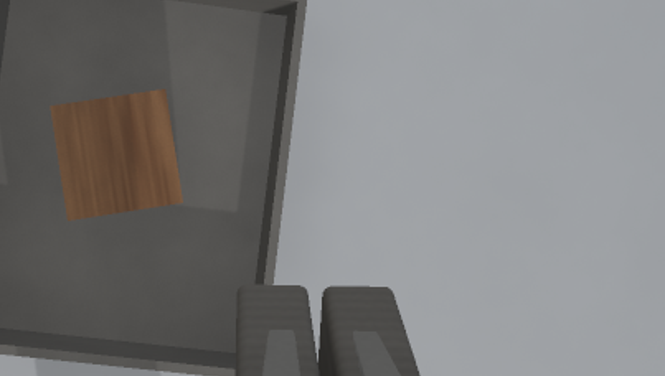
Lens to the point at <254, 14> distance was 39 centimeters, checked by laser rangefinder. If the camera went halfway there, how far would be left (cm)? 19.5 centimeters
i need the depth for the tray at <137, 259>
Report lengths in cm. About 38.1 centimeters
